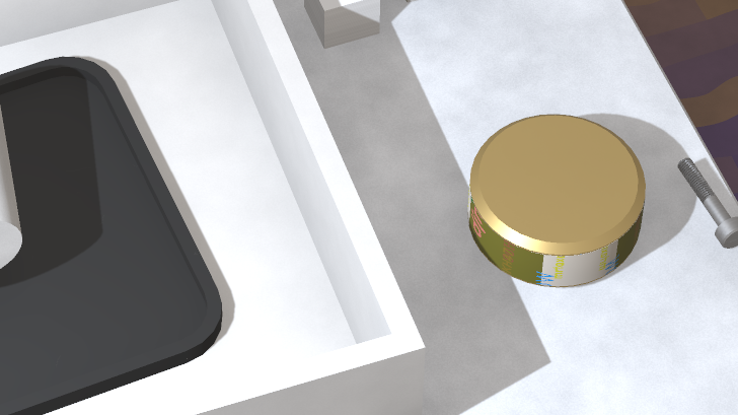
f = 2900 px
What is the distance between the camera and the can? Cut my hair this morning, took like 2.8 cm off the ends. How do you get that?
Real span: about 8.4 cm
Edge pixels: (468, 194), (643, 207)
Span in pixels = sqrt((643 - 468)^2 + (207 - 194)^2) = 175 px
Distance = focal length * real span / span in pixels = 2900 * 8.4 / 175 = 139.2 cm
